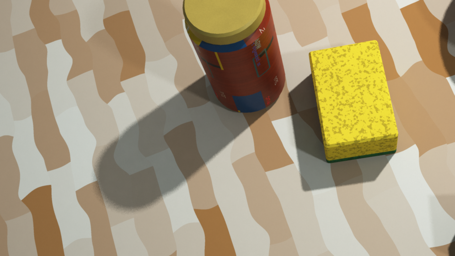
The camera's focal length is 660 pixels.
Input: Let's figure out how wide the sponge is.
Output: Approximately 0.061 metres.
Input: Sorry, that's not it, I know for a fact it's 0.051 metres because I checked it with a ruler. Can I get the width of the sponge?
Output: You said it's 0.051 metres.
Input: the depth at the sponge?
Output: The depth is 0.465 metres.
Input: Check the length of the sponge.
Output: 0.083 metres.
